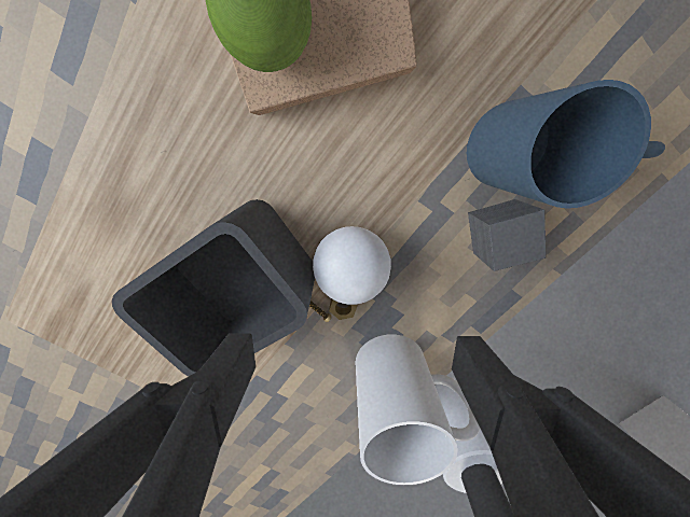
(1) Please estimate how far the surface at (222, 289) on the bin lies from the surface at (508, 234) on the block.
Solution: 26.6 centimetres
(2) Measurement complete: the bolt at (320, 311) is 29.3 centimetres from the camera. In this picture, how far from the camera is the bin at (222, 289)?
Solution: 28.6 centimetres
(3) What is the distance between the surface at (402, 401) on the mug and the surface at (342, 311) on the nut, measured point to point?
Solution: 10 centimetres
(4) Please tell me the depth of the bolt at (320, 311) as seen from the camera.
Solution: 29.3 centimetres
